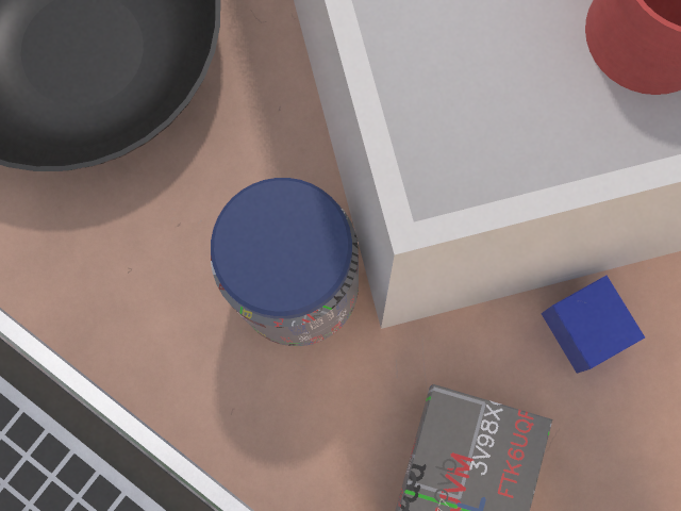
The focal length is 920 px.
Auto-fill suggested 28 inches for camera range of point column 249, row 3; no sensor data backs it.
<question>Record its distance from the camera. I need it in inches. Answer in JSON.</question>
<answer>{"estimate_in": 23.1}</answer>
